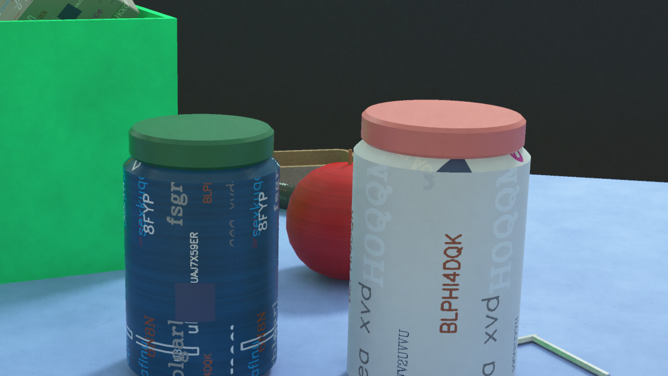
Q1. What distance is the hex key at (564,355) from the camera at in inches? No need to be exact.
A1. ~25 inches

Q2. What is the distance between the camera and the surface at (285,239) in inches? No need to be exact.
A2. ~33 inches

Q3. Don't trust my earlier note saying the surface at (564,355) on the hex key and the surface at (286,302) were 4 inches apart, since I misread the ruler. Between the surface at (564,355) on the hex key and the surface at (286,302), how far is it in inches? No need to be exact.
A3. ~7 inches

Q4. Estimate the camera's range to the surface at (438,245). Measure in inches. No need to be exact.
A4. ~21 inches

